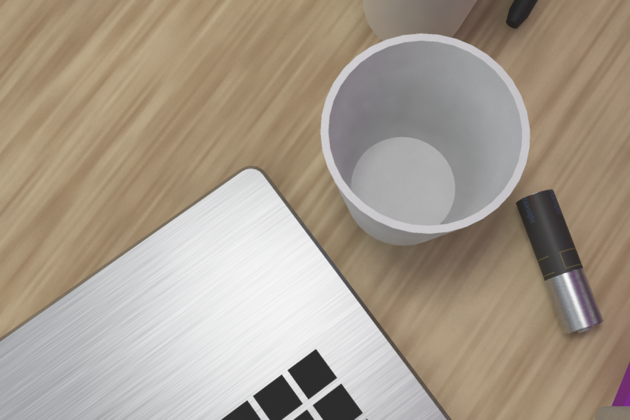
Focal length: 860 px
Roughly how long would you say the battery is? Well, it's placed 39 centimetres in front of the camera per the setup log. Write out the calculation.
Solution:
Distance = 39.0 cm, as given
Opposite edges: (532, 193), (585, 330)
Apparent size = √((585 − 532)² + (330 − 193)²) = 147 px
Physical size = distance × apparent size ÷ focal length = 39.0 × 147 ÷ 860 = 6.7 cm
